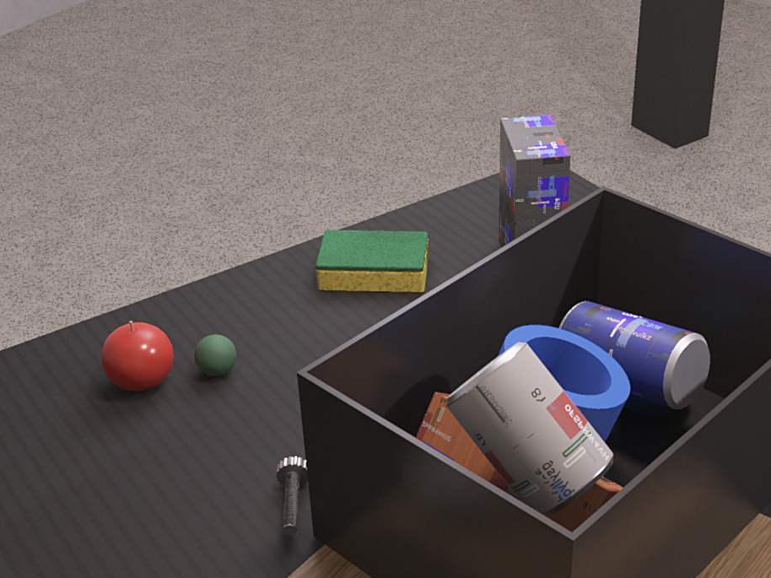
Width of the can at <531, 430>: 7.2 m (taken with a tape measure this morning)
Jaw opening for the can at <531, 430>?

About 7.2 centimeters, going by the photo. Is 7.2 m a typo?

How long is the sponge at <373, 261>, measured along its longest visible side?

11.6 centimeters

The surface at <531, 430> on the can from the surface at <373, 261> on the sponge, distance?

48.6 centimeters

